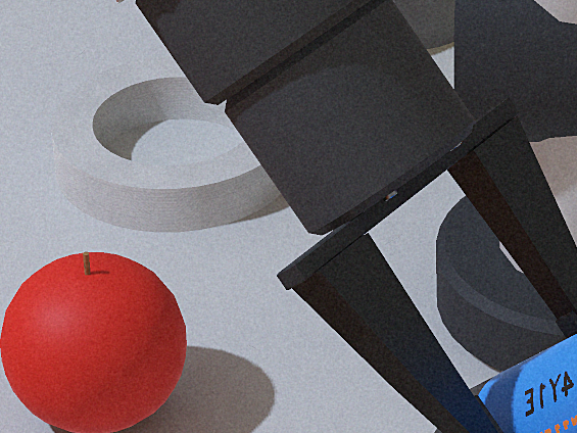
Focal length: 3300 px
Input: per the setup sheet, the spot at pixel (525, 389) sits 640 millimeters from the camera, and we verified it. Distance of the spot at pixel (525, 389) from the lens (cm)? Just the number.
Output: 64
